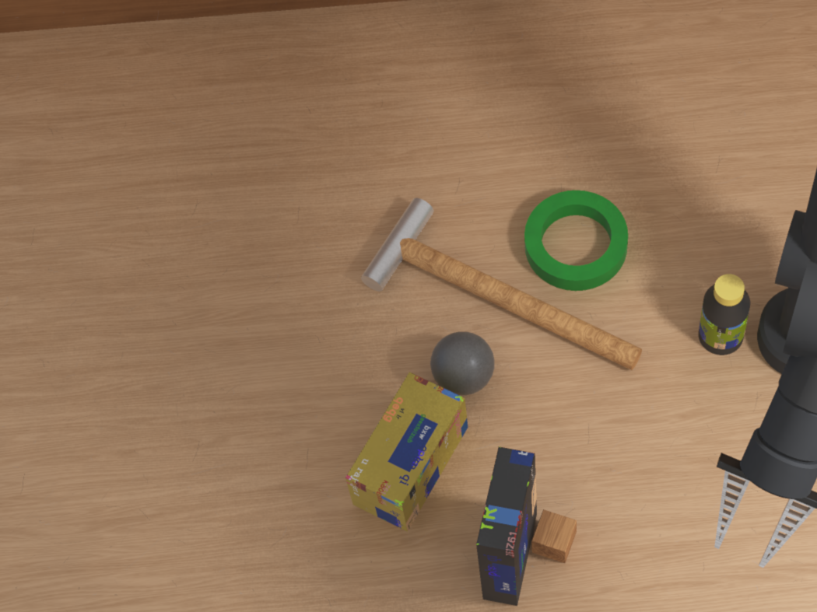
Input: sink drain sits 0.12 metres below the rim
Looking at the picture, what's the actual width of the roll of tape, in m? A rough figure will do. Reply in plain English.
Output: Roughly 0.1 metres.
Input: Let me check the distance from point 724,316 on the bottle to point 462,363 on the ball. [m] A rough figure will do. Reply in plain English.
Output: I get 0.3 metres.
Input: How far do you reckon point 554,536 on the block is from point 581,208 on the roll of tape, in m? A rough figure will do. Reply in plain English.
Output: Straight line: 0.4 metres.
